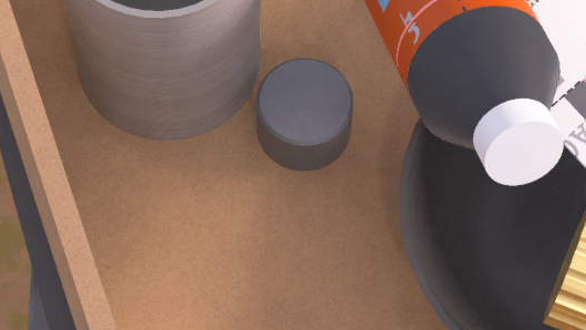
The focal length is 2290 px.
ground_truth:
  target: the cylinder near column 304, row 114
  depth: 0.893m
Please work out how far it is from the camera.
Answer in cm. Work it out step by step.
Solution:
Distance = 89.3 cm (your figure)
Answer: 89.3 cm
